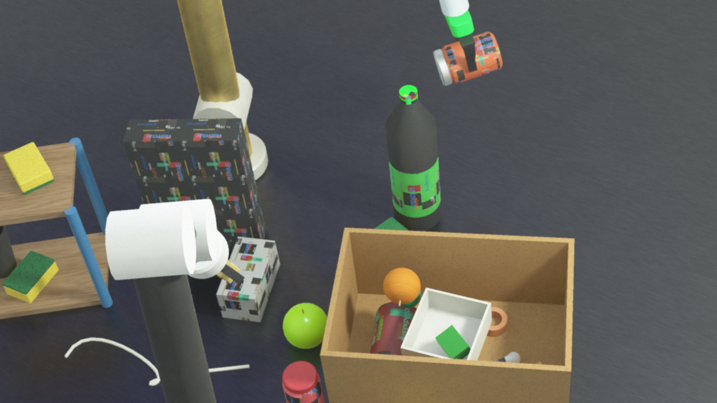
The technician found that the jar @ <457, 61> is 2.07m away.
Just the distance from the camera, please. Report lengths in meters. 2.07 metres.
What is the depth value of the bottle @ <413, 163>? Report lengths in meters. 2.08 metres.
